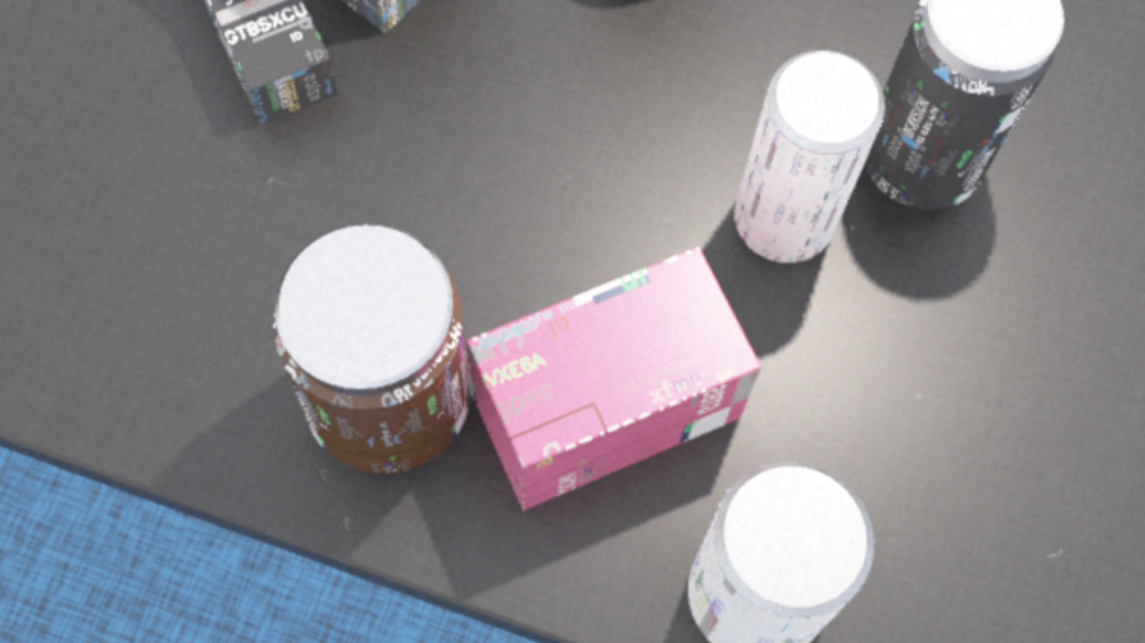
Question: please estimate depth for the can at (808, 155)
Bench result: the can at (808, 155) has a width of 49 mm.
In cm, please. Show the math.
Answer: Real span = 4.9 cm (as stated)
Edges: (755, 140), (857, 174)
Apparent span = √((857 - 755)² + (174 - 140)²) = 108 px
Focal length ≈ 1600 px
Depth = focal length × real span / apparent span = 1600 × 4.9 / 108 = 72.6 cm
